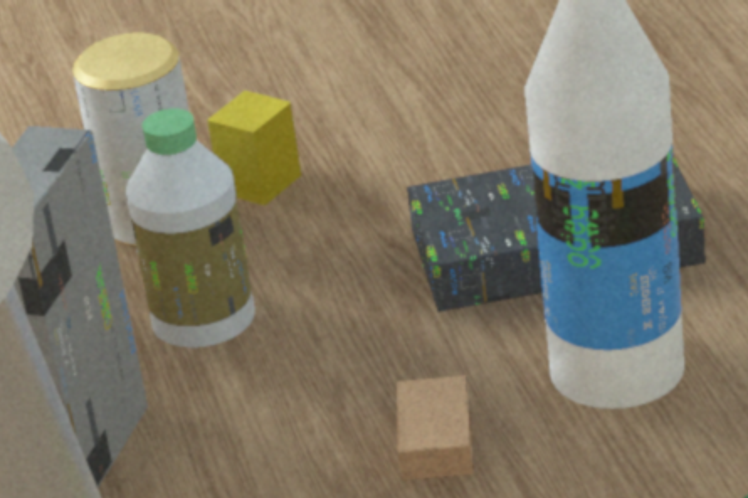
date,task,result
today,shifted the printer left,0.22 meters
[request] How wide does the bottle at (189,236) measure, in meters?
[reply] 0.06
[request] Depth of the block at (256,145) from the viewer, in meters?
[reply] 1.68
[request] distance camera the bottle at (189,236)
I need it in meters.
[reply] 1.54
